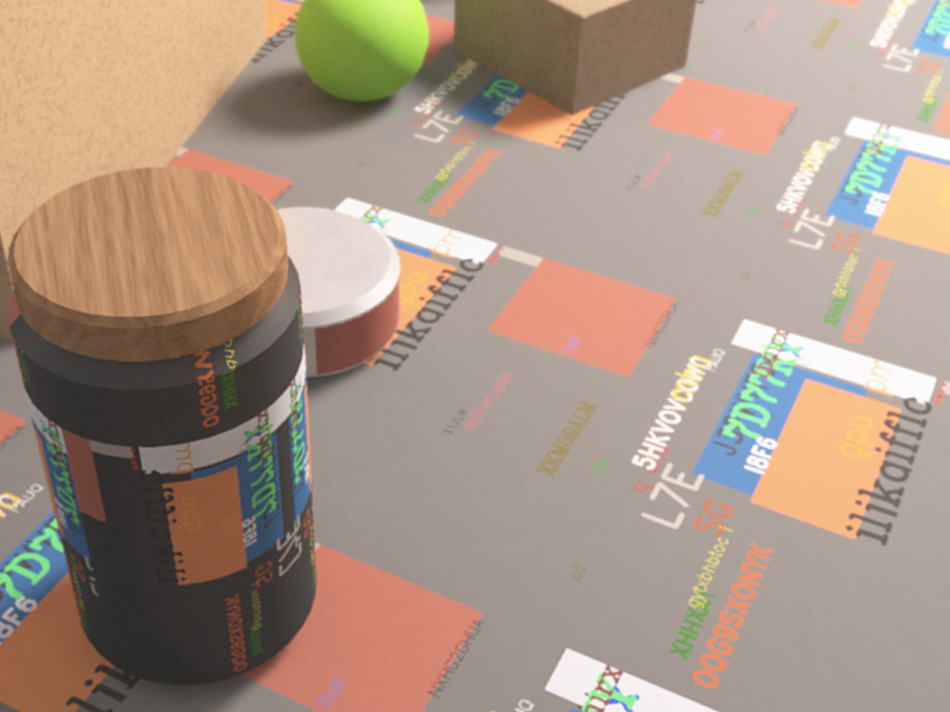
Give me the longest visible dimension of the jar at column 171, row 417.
16.5cm
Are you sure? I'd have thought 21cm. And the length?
16.5cm
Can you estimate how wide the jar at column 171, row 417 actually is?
7.8cm
